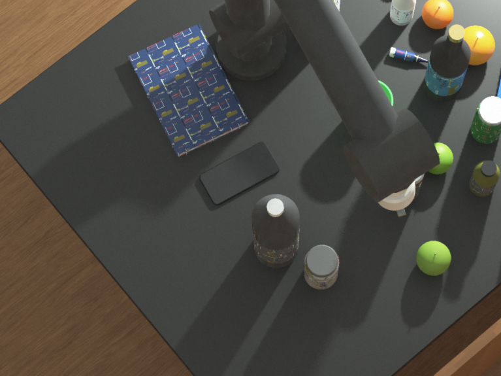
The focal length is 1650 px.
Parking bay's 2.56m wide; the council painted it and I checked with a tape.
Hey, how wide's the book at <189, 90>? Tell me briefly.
Looks like 0.16m.
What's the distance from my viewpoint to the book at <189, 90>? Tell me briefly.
About 3.3m.
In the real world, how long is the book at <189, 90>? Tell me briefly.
0.23m, roughly.
